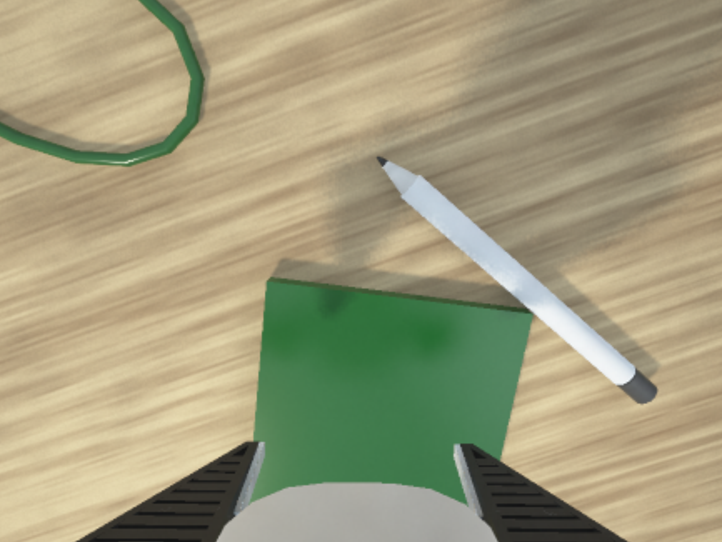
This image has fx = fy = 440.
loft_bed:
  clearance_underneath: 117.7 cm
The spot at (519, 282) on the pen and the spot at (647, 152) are 6.5 cm apart.
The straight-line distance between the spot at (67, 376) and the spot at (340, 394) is 10.5 cm.
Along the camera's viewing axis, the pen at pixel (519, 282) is 15.5 cm out.
